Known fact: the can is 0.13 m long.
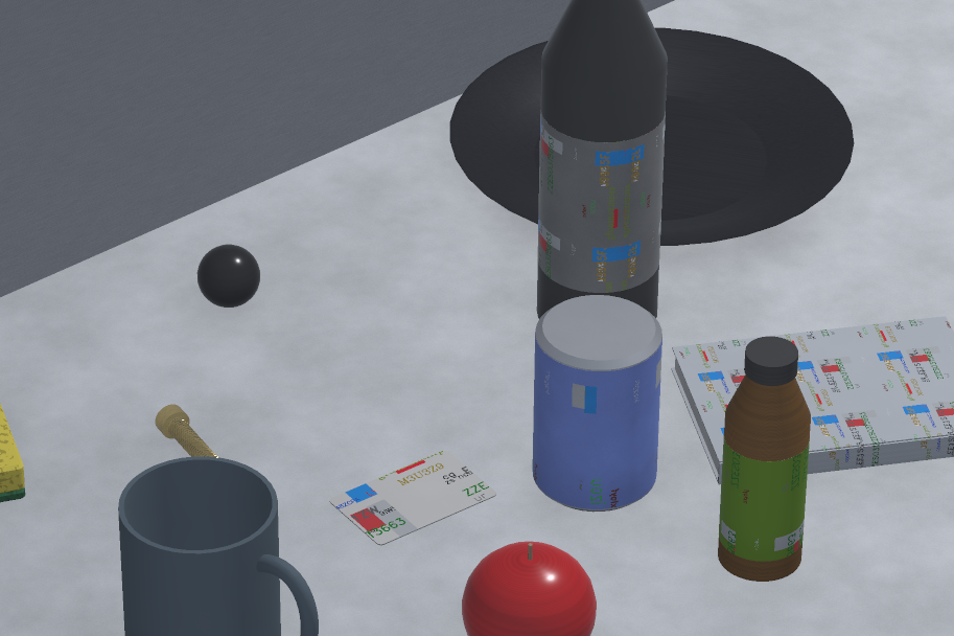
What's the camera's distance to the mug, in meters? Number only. 2.39
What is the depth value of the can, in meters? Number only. 2.54
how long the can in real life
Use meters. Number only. 0.13
